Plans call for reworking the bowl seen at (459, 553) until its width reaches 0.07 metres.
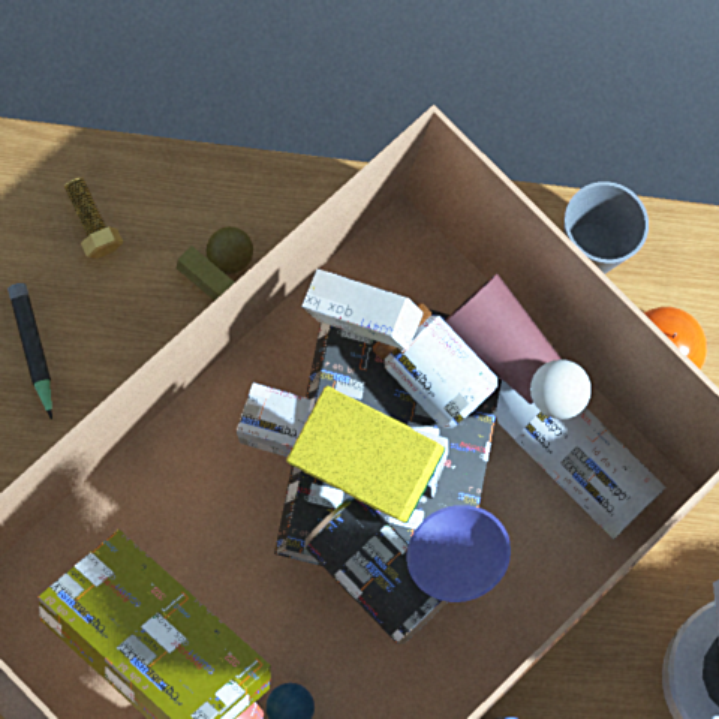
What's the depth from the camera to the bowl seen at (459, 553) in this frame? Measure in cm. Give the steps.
Physical span ≈ 8.7 cm
Edge pixels: (412, 576), (504, 530)
Apparent span = √((504 - 412)² + (576 - 530)²) = 103 px
Focal length ≈ 3110 px
Depth = focal length × physical span / apparent span = 3110 × 8.7 / 103 = 262.7 cm
